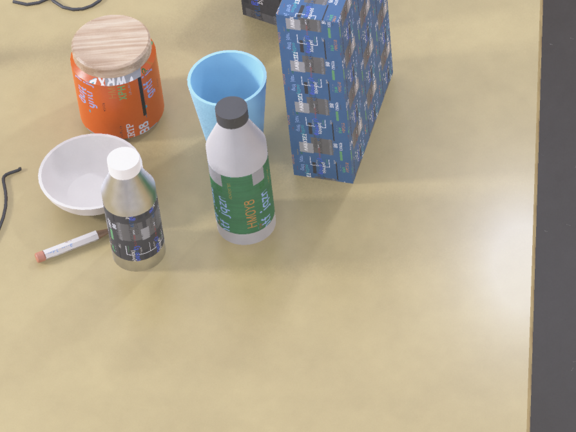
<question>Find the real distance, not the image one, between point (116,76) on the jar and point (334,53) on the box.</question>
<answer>0.24 m.</answer>
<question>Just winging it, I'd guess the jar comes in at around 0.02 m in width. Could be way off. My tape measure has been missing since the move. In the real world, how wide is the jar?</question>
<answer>0.08 m.</answer>
